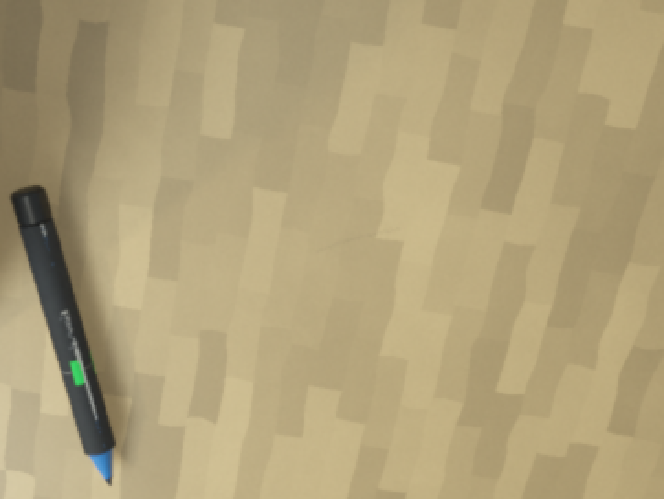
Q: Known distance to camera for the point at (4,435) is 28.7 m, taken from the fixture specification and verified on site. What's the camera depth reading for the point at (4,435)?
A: That 28.7 m doesn't fit this picture. I'd estimate 28.7 centimetres.
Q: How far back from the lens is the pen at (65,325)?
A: Roughly 26.5 centimetres from the viewpoint.
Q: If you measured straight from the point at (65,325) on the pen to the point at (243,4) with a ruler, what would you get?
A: 10.6 centimetres
